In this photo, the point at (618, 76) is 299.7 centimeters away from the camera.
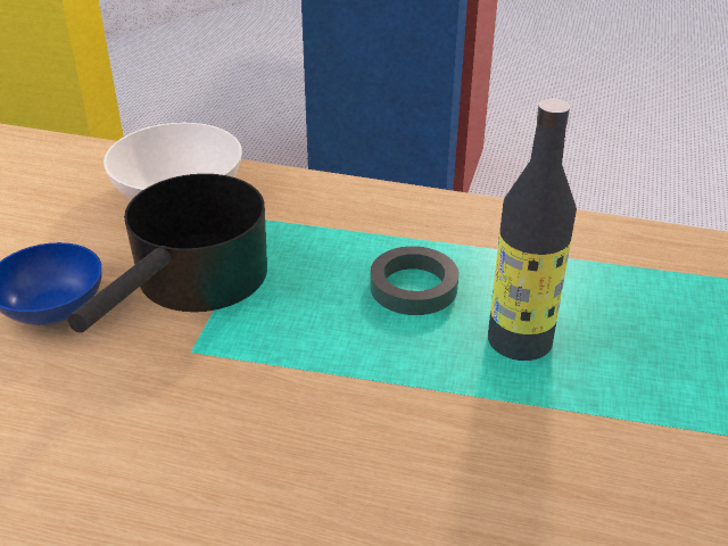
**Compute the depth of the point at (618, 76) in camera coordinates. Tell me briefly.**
The point at (618, 76) sits 299.7 centimeters from the camera.

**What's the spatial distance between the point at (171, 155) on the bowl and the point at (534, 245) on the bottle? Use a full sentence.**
Taking depth into account, the point at (171, 155) on the bowl and the point at (534, 245) on the bottle are 51.5 centimeters apart.

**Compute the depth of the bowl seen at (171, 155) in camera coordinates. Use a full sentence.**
Relative to the camera, the bowl seen at (171, 155) sits at a depth of 106.6 centimeters.

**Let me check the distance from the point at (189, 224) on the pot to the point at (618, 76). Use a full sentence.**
The distance from the point at (189, 224) on the pot to the point at (618, 76) is 237.8 centimeters.

